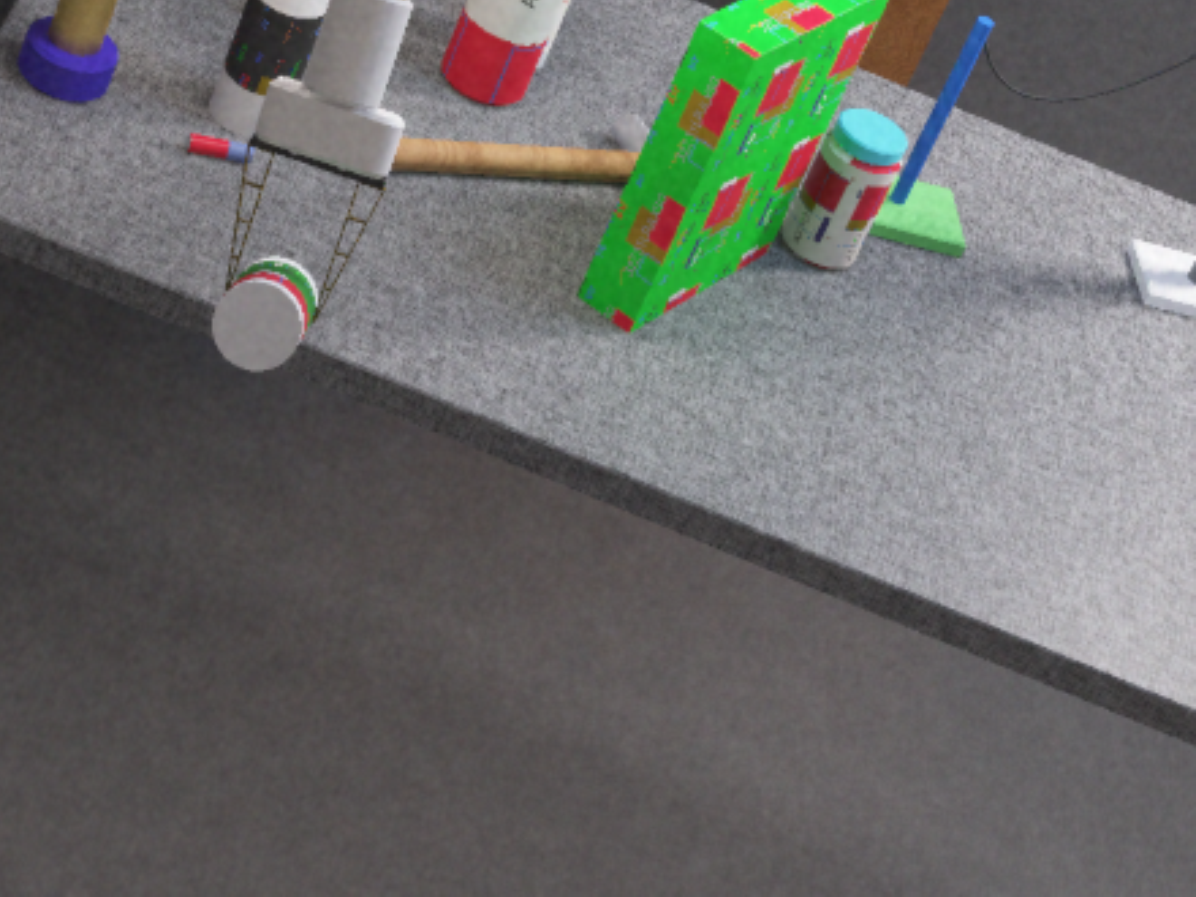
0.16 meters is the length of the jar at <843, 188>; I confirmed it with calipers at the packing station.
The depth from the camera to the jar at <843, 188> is 3.9 meters.
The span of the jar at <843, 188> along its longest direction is 0.16 meters.
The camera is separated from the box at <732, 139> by 3.66 meters.
